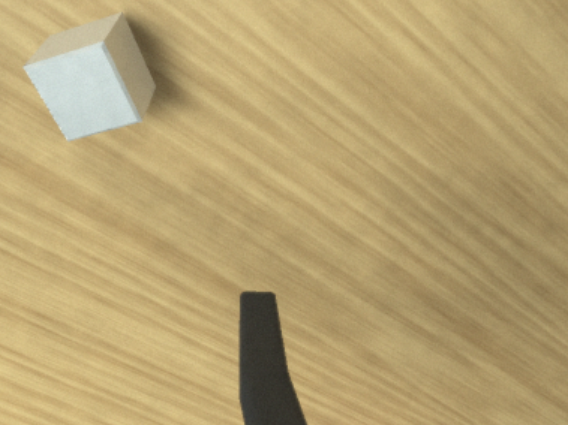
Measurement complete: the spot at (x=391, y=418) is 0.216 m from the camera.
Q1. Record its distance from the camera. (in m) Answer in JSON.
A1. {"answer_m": 0.216}

